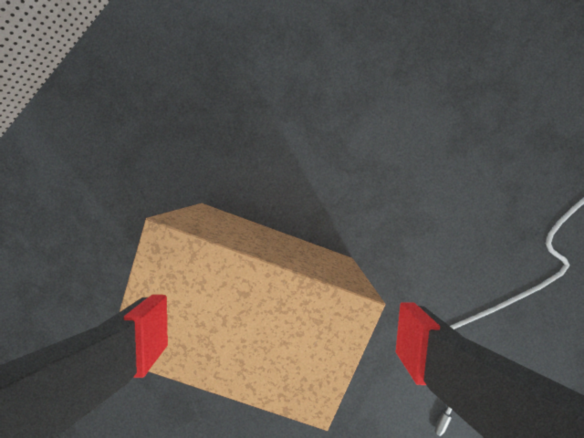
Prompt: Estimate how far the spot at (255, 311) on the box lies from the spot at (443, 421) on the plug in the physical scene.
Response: 25 centimeters

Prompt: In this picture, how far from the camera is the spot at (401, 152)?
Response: It's roughly 22.8 centimeters from the lens.

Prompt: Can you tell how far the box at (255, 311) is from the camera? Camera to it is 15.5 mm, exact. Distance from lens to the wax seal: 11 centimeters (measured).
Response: 15.5 mm can't be right. It looks like about 15.5 centimeters.

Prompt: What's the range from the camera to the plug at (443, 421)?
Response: Depth: 26 centimeters.

